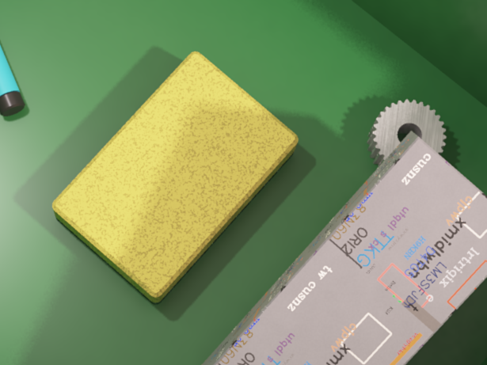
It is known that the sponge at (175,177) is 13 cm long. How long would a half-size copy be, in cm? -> 6.5 centimetres.
